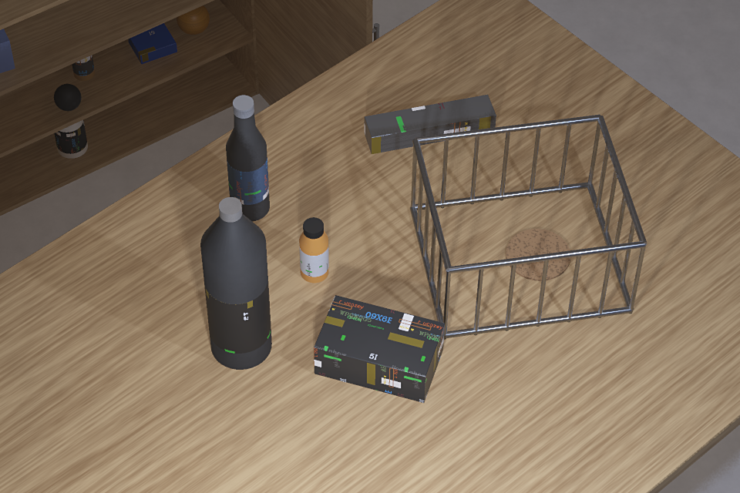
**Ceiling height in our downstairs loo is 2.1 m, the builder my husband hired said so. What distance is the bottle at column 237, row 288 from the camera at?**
2.45 m

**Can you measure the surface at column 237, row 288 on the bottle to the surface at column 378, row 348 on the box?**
0.23 m

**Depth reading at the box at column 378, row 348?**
2.54 m

